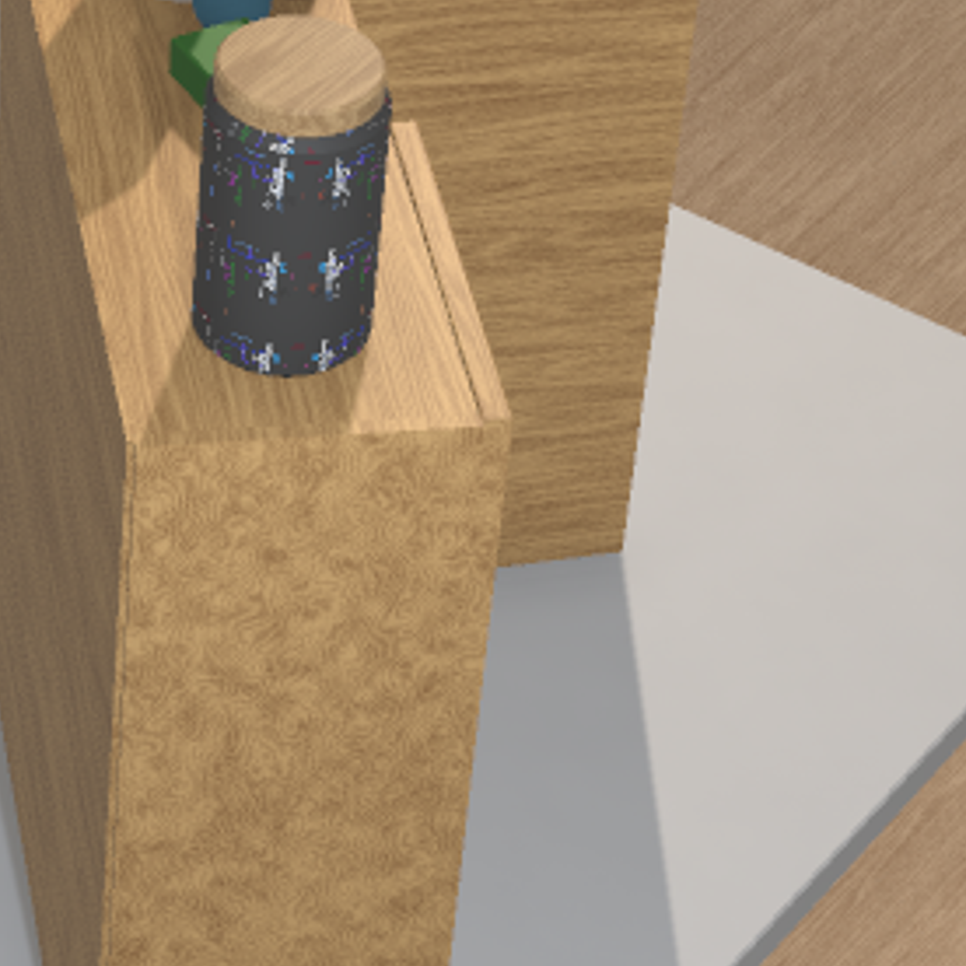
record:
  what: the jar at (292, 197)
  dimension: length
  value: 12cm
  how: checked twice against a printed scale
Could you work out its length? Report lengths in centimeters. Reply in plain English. The longest visible dimension of the jar at (292, 197) is 12cm.
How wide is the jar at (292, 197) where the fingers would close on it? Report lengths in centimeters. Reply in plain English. The width of the jar at (292, 197) is 6cm.
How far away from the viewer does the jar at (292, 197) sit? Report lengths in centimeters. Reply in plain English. The camera is separated from the jar at (292, 197) by 150cm.
